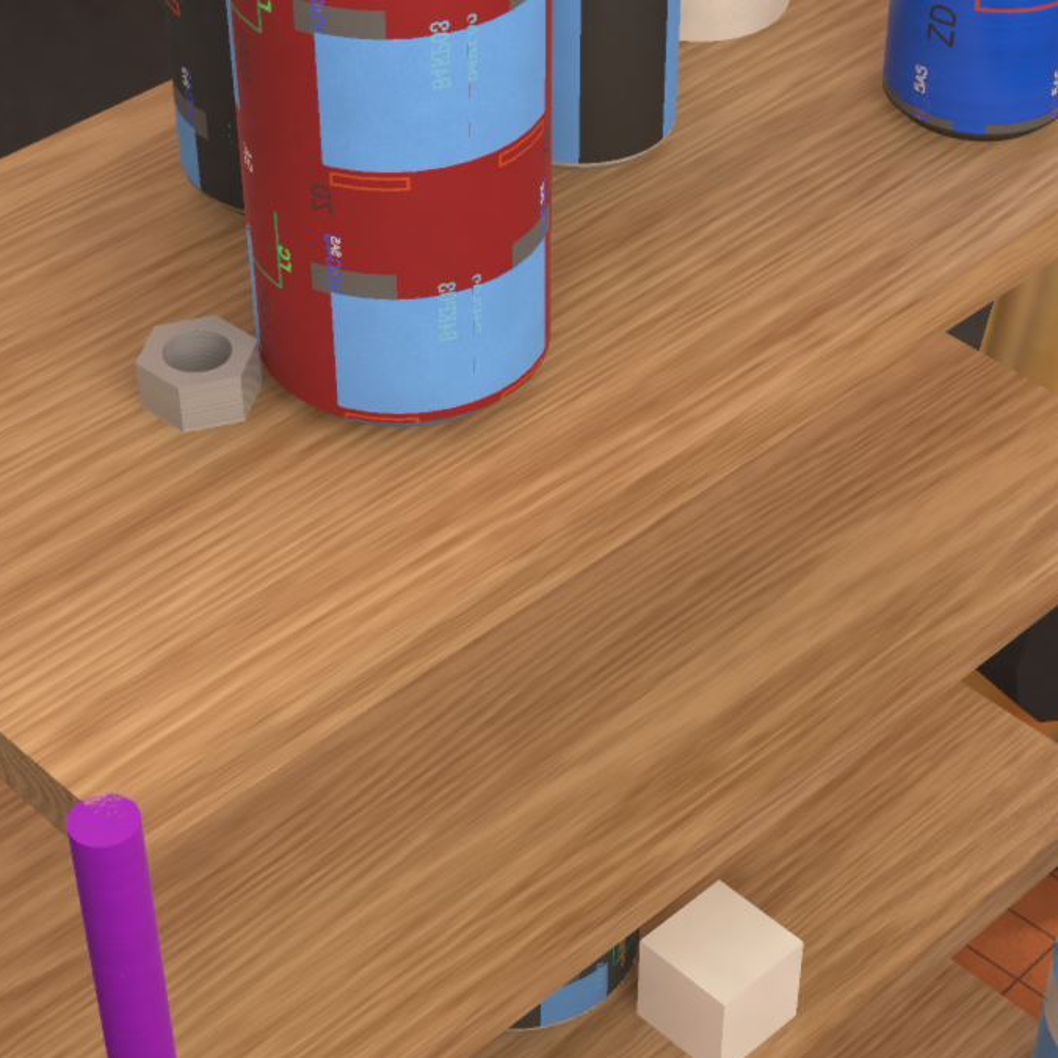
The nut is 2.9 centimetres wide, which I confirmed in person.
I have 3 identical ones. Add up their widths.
8.7 centimetres
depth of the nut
63.1 centimetres
